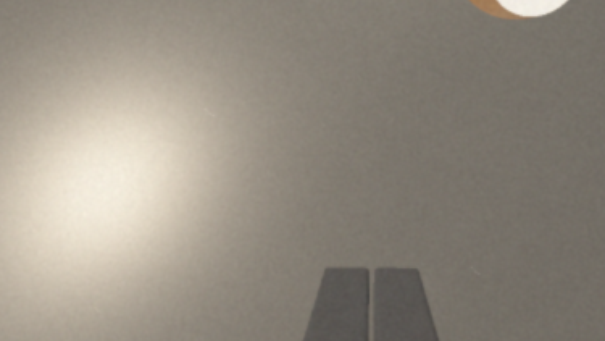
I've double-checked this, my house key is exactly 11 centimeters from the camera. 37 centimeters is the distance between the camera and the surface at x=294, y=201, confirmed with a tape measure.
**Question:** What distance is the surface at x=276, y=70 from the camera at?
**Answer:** 33 centimeters

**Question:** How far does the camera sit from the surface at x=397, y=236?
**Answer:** 36.9 centimeters

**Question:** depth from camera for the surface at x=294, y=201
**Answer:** 37 centimeters

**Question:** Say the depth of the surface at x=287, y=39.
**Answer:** 32 centimeters

